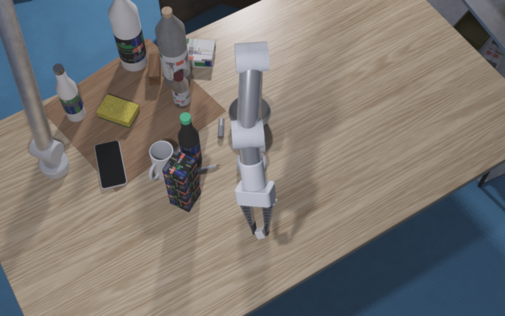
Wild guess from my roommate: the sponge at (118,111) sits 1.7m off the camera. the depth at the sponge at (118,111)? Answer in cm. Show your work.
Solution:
True size: about 12.0 cm
Opposite edges: (100, 104), (136, 117)
Apparent size = sqrt((136 - 100)^2 + (117 - 104)^2) = 38 px
Focal length: about 680 px
Depth = focal length * true size / apparent size = 680 * 12.0 / 38 = 214.7 cm
